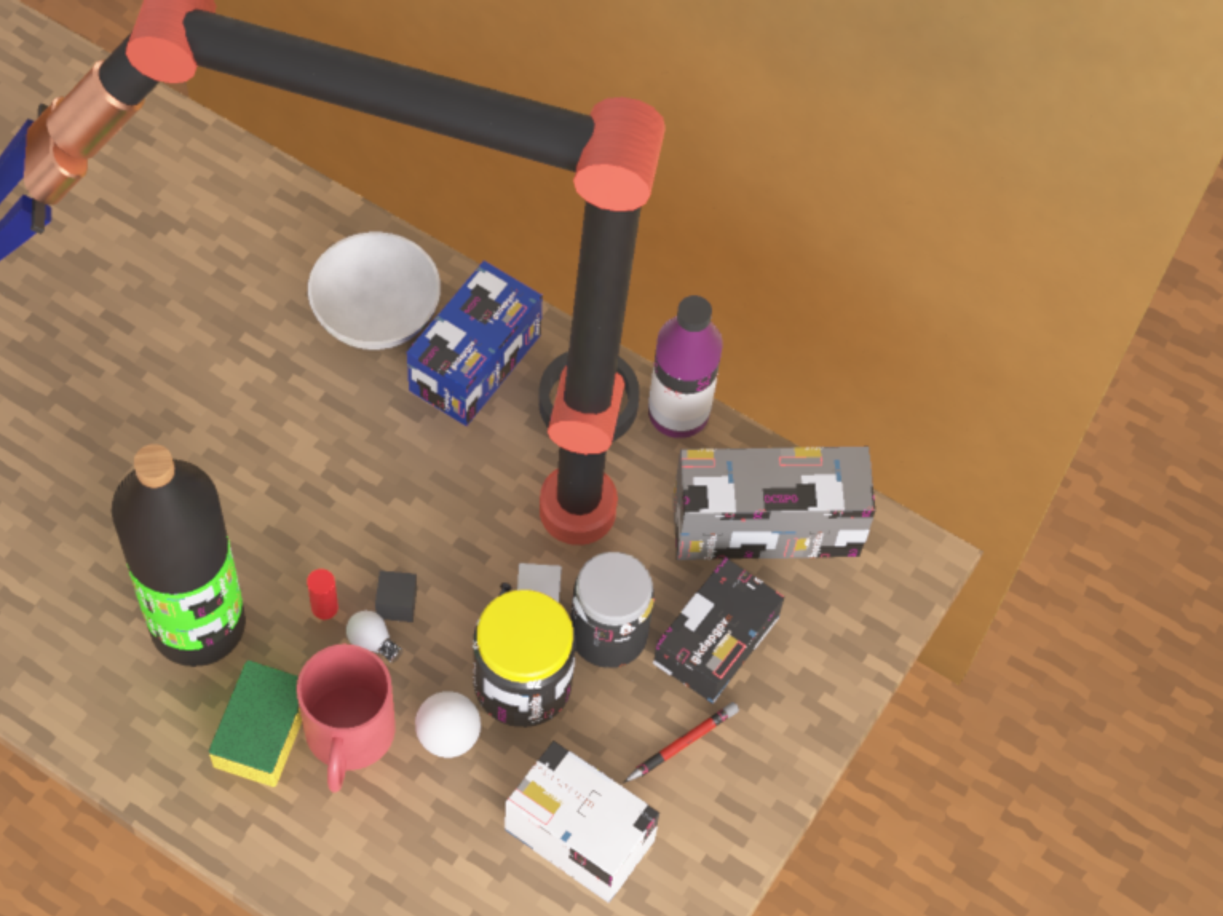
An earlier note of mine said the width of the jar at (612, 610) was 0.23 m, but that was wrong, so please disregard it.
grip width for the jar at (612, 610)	0.07 m
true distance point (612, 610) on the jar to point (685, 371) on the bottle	0.24 m
